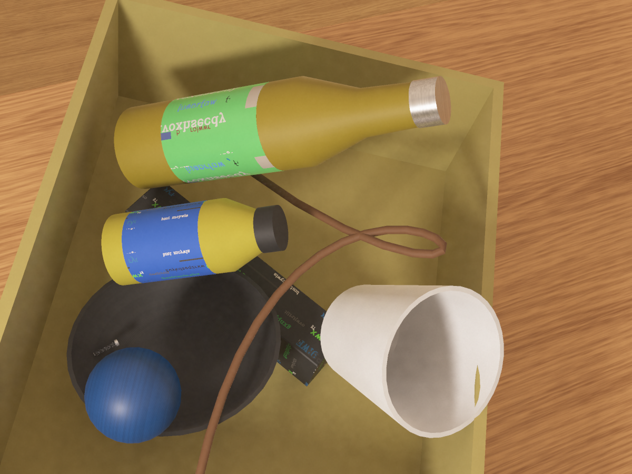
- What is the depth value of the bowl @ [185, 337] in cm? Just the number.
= 64.6
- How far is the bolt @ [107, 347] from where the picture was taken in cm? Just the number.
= 62.1
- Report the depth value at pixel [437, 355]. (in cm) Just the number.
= 60.5
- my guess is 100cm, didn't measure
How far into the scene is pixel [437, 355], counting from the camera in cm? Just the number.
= 60.5
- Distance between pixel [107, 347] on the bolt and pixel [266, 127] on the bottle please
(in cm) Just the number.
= 18.3
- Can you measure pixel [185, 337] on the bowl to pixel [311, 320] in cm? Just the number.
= 9
